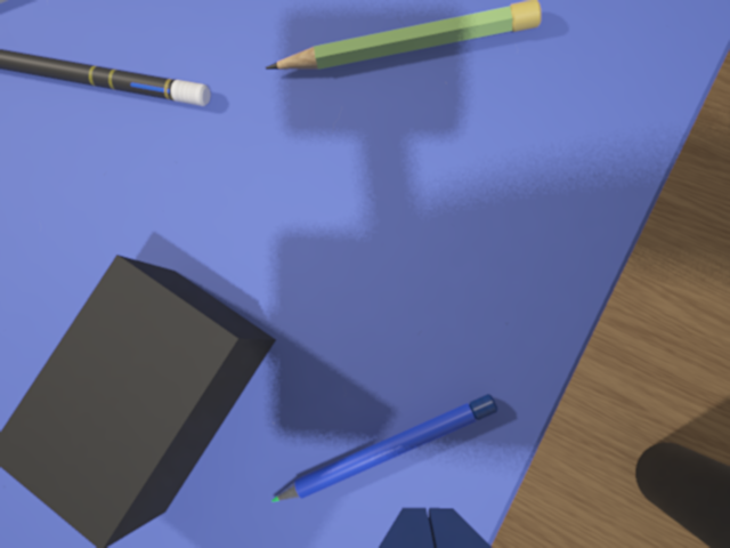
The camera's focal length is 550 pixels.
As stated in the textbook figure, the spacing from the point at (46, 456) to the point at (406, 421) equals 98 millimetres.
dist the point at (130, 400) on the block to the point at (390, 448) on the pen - 72 millimetres.
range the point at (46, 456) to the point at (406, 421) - 98 millimetres.
